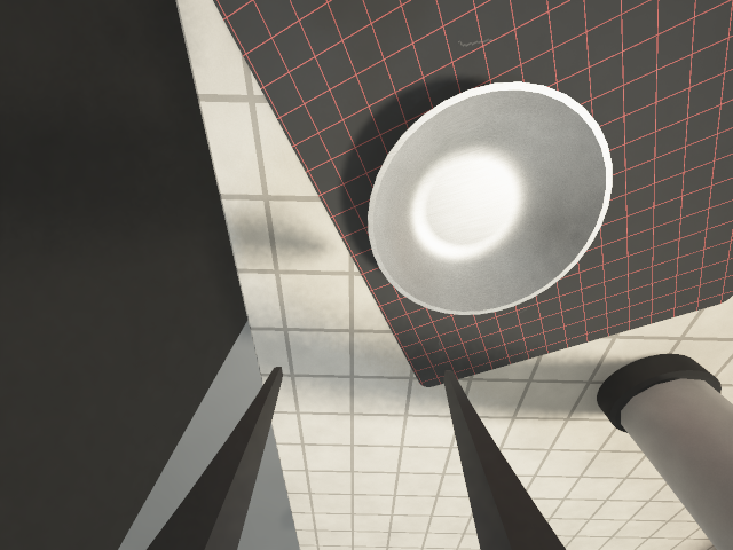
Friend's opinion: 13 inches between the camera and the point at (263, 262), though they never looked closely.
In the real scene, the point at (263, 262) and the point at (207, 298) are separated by 28 inches, point to point.
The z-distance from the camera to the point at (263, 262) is 9 inches.
